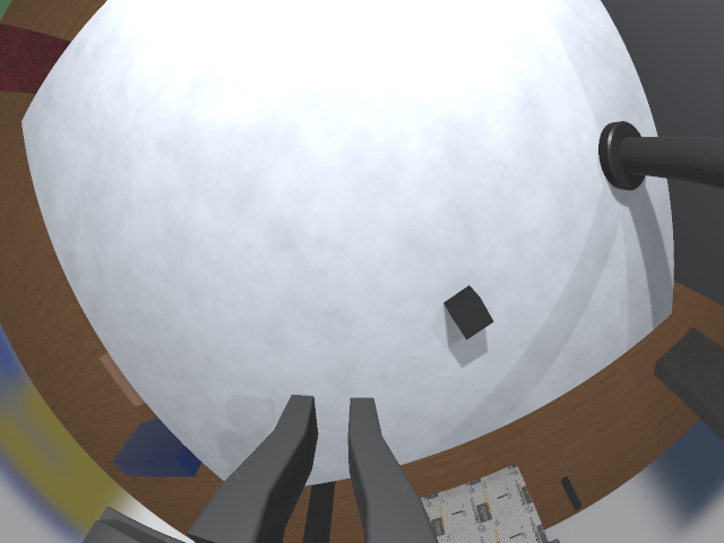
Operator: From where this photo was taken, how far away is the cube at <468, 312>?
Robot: ~284 mm.
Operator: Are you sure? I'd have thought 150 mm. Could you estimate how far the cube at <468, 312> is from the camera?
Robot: ~284 mm.
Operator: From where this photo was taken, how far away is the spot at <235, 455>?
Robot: ~419 mm.
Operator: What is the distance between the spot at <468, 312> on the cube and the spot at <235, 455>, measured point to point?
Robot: ~462 mm.
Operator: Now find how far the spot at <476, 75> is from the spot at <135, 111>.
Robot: ~405 mm.
